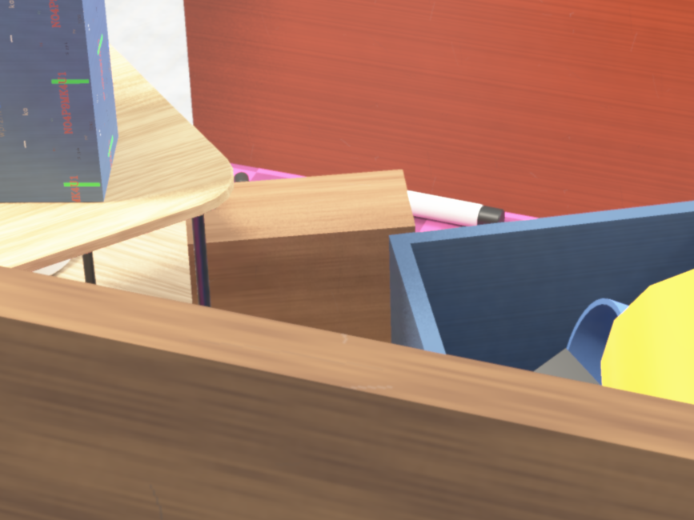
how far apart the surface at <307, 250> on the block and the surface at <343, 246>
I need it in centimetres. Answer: 2cm.
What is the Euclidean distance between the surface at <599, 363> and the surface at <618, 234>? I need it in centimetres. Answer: 8cm.
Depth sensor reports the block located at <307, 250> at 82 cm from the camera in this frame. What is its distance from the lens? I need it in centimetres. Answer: 82cm.
